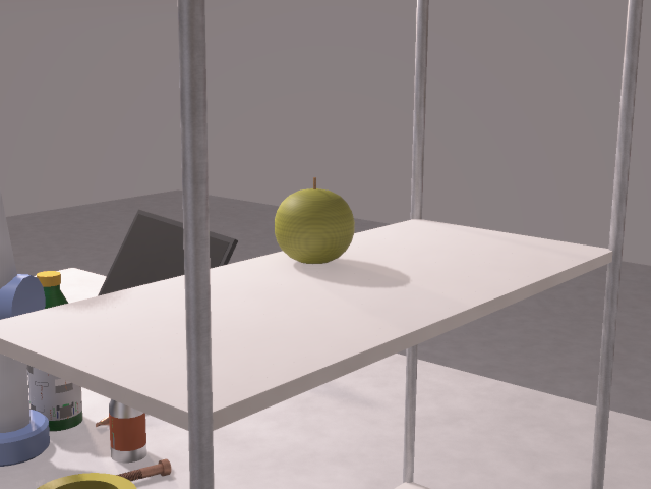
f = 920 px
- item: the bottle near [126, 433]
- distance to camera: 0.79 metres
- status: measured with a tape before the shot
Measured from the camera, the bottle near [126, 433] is 0.79 metres away.
